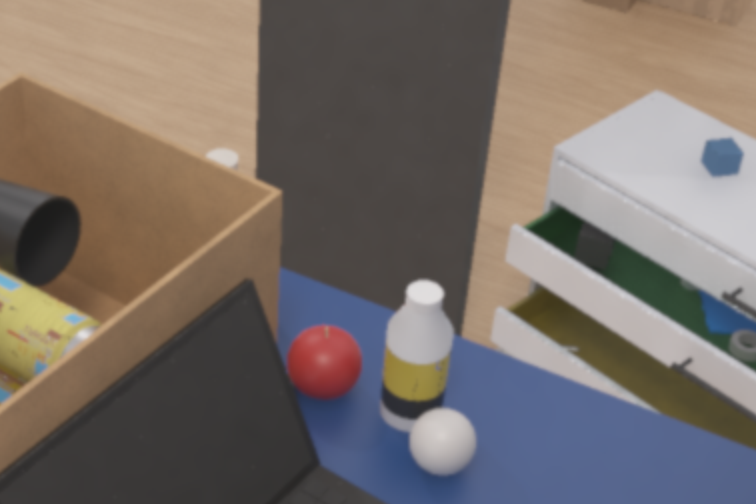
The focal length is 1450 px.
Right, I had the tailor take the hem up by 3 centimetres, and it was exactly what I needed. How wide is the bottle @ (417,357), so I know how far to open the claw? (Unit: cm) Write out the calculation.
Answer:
Distance ≈ 124.8 cm
Edge pixels: (386, 352), (448, 360)
Span in the image = √((448 − 386)² + (360 − 352)²) = 63 px
Real span = distance × span in the image / focal length = 124.8 × 63 / 1450 = 5.4 cm
